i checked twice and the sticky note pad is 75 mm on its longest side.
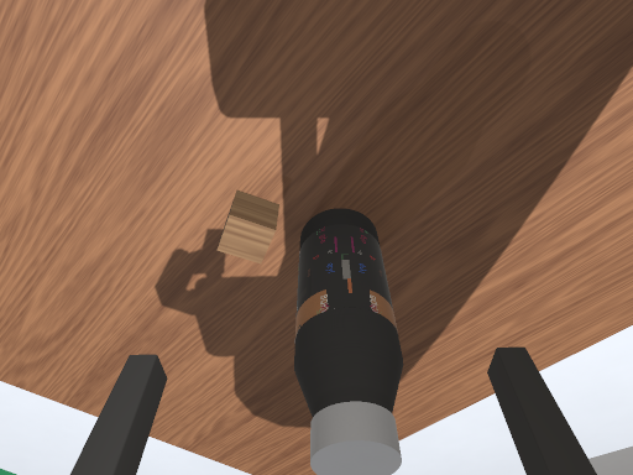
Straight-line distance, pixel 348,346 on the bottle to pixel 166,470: 352 mm.
